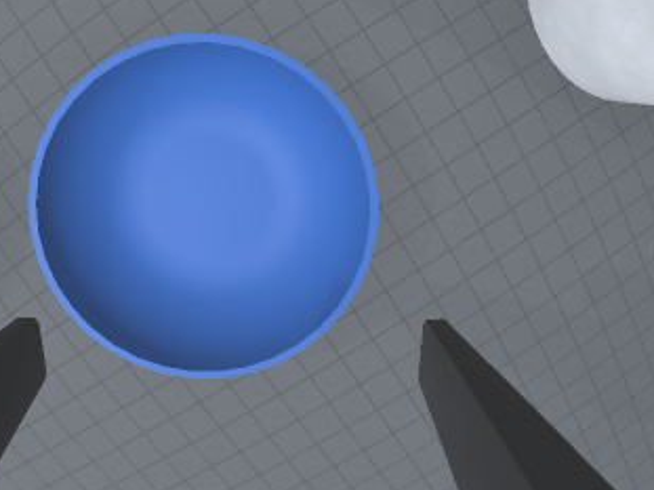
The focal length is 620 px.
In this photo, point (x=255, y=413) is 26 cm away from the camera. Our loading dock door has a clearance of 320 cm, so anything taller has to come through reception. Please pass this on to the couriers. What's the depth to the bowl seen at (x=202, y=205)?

23 cm.

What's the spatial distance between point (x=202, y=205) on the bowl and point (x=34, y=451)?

I get 15 cm.

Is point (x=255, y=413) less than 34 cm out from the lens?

Yes

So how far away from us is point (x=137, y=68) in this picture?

The camera is 20 cm from point (x=137, y=68).

